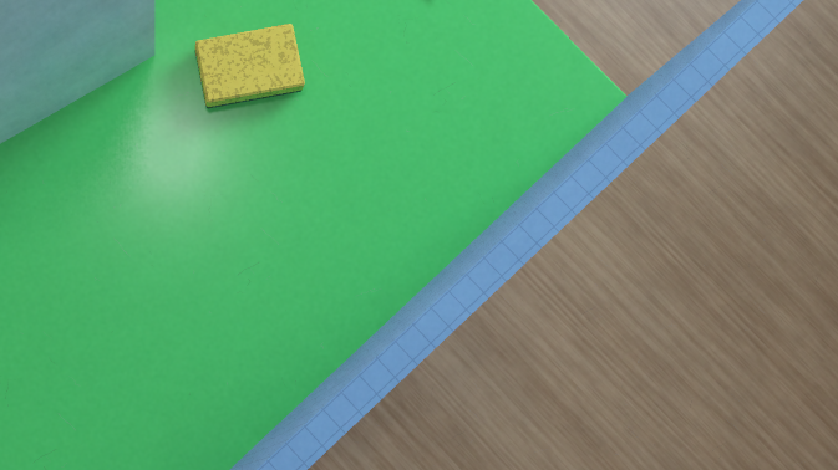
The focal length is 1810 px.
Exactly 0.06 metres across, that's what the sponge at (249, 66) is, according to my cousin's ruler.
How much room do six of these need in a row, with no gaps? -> That comes to 0.36 metres.
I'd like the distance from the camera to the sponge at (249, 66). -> The depth is 1.59 metres.
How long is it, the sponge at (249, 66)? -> 0.09 metres end to end.
